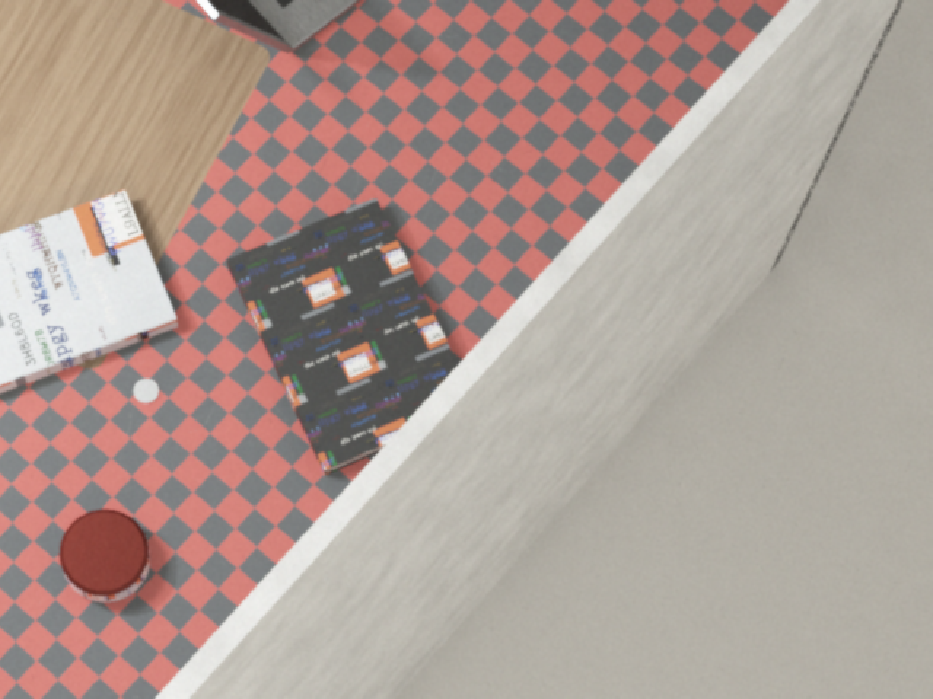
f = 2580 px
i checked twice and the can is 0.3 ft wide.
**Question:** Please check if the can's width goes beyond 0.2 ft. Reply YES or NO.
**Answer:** YES

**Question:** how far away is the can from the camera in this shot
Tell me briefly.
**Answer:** The depth is 8.7 ft.

